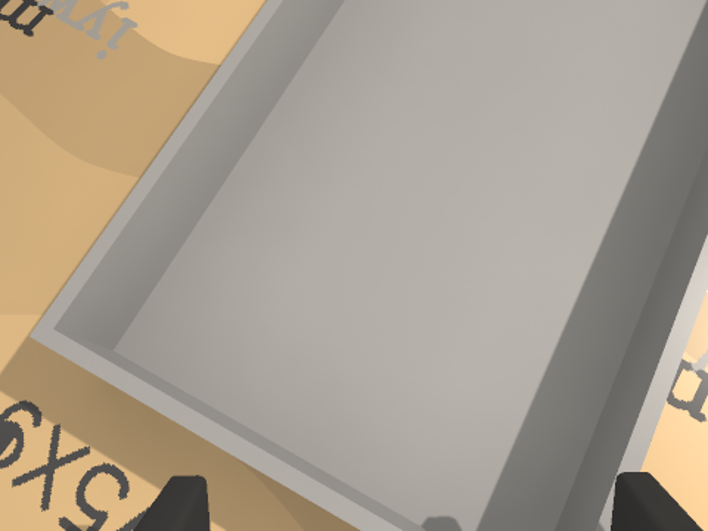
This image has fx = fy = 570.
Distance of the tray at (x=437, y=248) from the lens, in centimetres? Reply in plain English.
The depth of the tray at (x=437, y=248) is 17.5 centimeters.

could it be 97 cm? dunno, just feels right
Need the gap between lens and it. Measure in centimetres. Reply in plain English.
The range from the camera to the tray at (x=437, y=248) is 17.5 centimeters.

